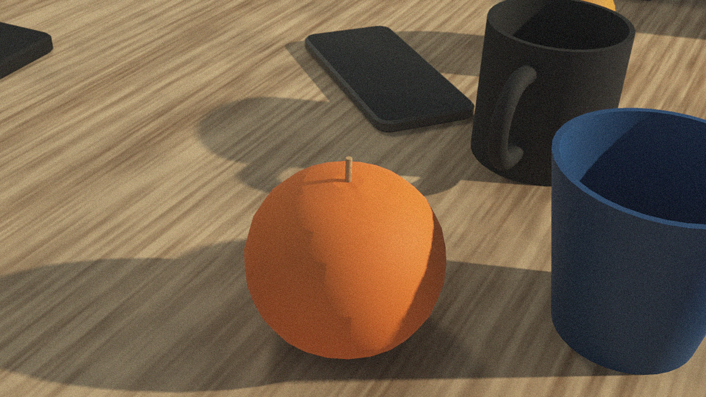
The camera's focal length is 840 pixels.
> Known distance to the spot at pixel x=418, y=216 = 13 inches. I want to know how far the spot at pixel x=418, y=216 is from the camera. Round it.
13 inches
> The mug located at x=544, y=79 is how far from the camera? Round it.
17 inches
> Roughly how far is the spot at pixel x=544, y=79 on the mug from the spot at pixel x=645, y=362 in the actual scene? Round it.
6 inches
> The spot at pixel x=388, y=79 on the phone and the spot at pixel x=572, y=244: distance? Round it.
10 inches
